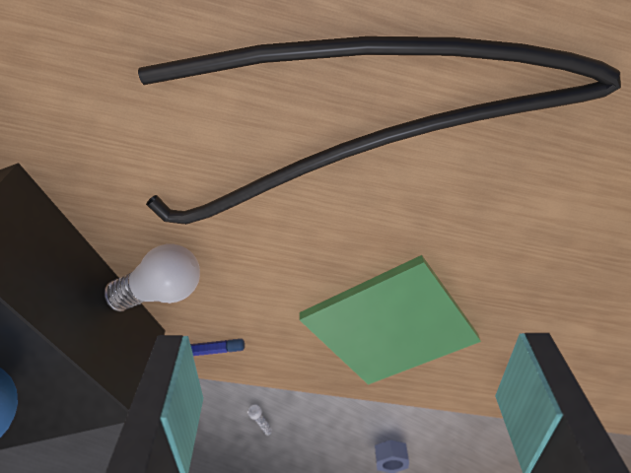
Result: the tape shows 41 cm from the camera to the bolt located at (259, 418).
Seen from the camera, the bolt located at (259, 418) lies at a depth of 41 cm.
